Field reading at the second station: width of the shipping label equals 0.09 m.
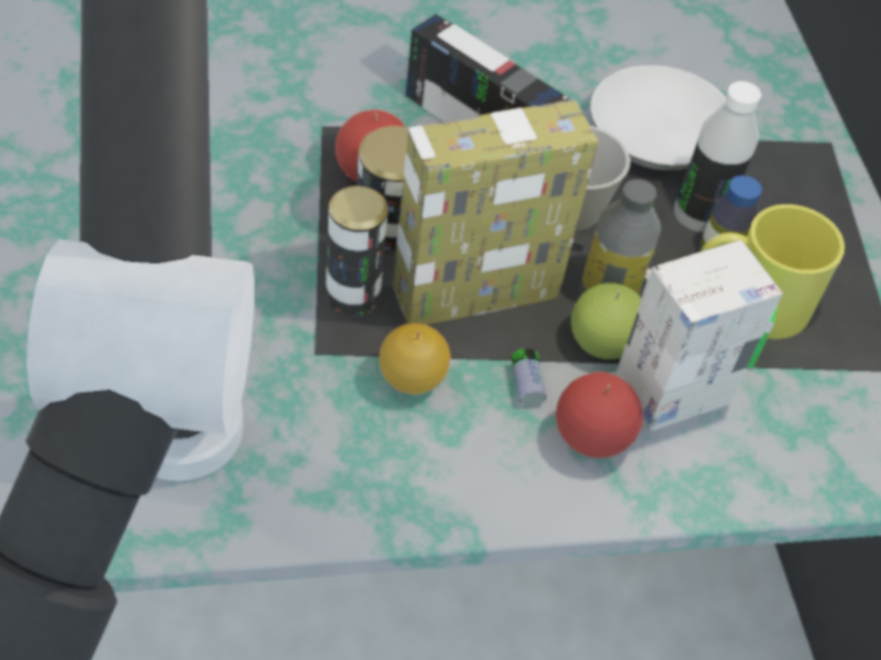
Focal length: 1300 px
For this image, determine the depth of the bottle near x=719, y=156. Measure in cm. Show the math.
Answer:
True size ≈ 5.5 cm
Opposite edges: (694, 147), (747, 166)
Size in pixels = sqrt((747 - 694)^2 + (166 - 147)^2) = 56 px
Distance from the camera = focal length * true size / size in pixels = 1300 * 5.5 / 56 = 127.7 cm
